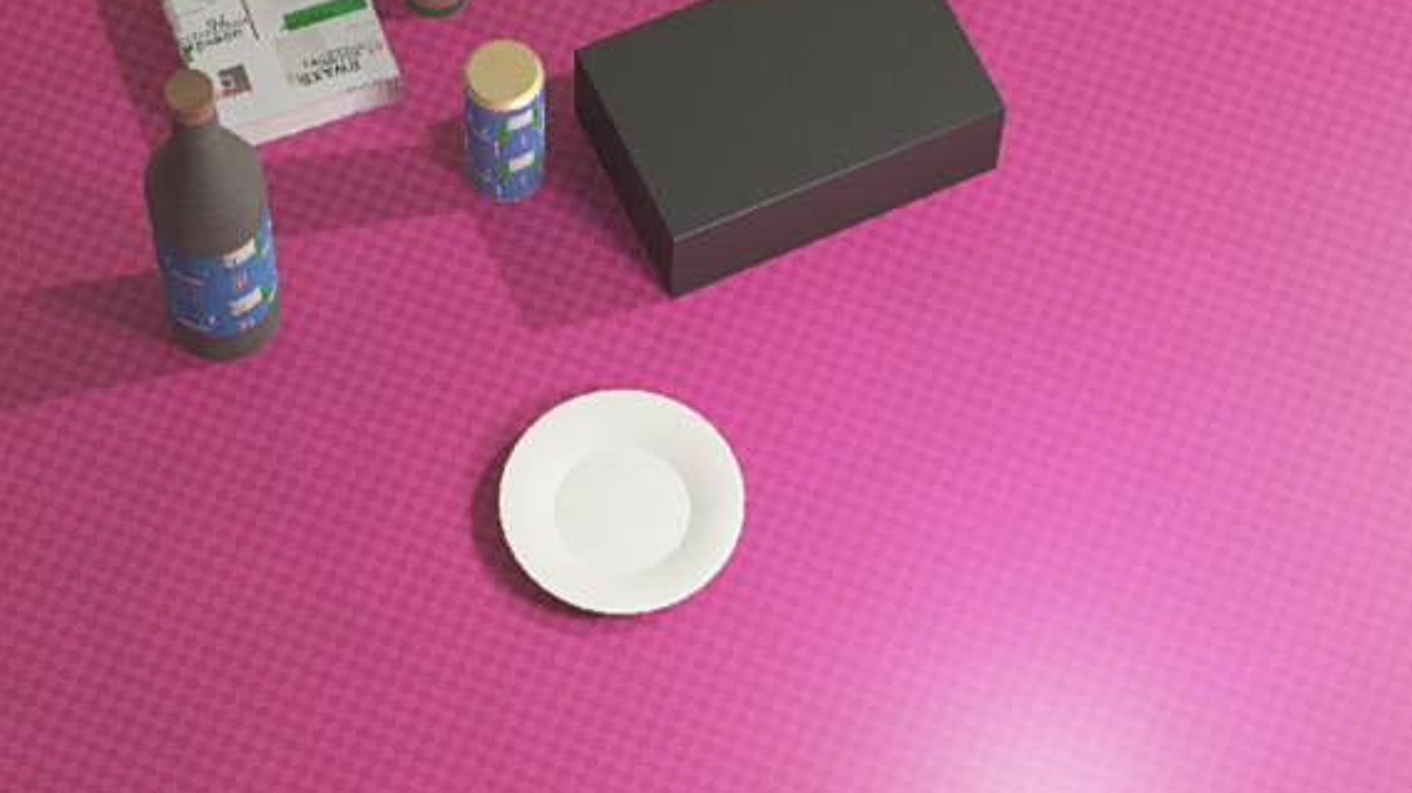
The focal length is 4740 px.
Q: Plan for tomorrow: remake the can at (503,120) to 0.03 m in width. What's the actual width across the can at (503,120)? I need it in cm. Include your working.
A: Distance from the camera ≈ 310.1 cm
Edges: (463, 120), (543, 120)
Span in the image = 543 − 463 = 80 px
Real span = distance from the camera × span in the image ÷ focal length = 310.1 × 80 ÷ 4740 = 5.2 cm
